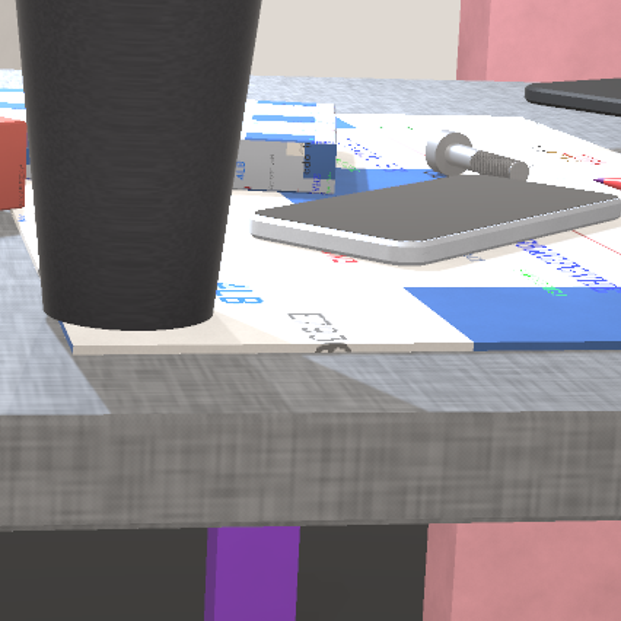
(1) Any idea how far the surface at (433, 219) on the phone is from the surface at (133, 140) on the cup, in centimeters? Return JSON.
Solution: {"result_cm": 18.3}
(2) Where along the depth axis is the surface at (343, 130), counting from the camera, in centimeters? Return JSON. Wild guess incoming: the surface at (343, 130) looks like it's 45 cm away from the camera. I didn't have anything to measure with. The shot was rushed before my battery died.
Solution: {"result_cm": 91.4}
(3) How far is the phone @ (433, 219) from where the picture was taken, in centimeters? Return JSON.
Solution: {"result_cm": 63}
